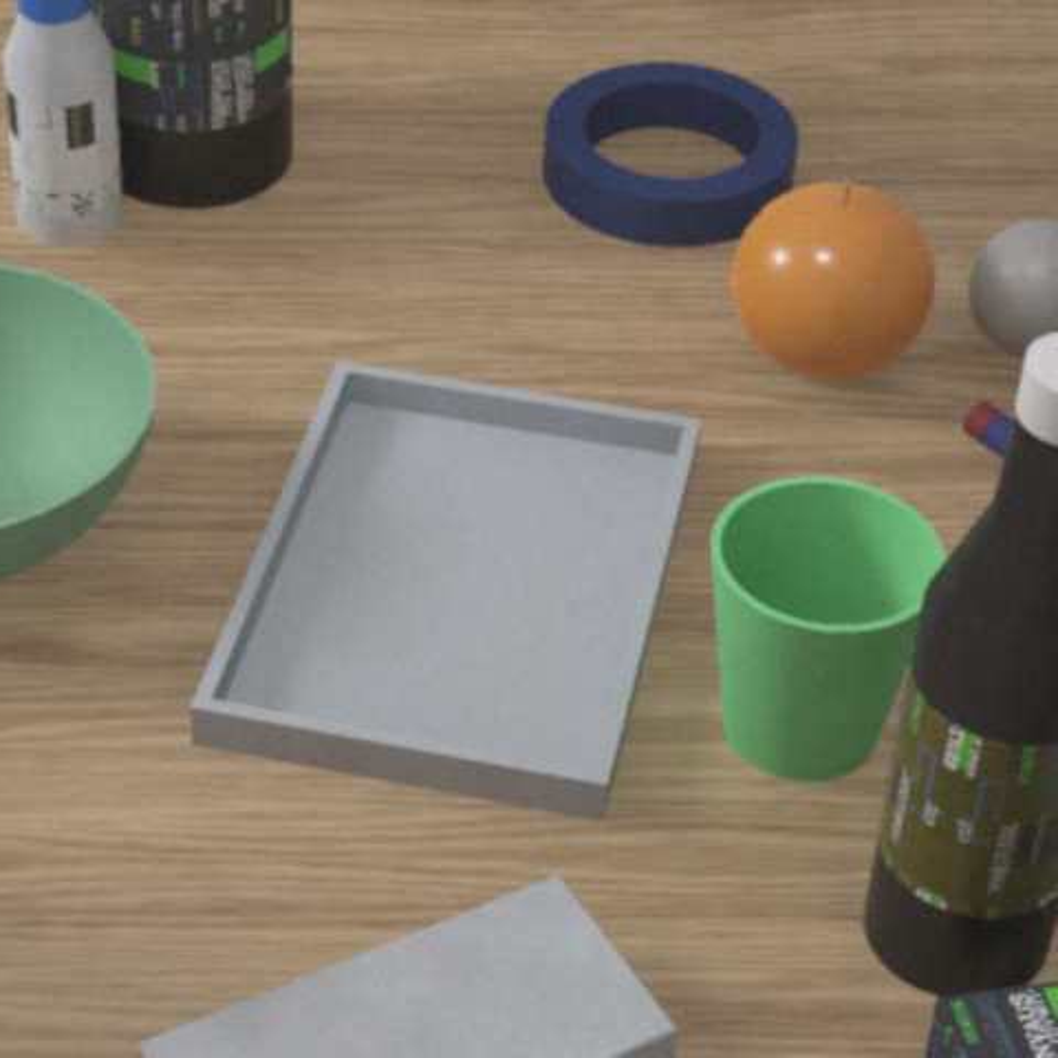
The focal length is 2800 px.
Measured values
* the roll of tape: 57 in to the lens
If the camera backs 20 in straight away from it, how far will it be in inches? 77 in
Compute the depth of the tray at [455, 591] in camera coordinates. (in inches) ~49.6 in
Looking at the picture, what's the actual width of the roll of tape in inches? ~5.3 in
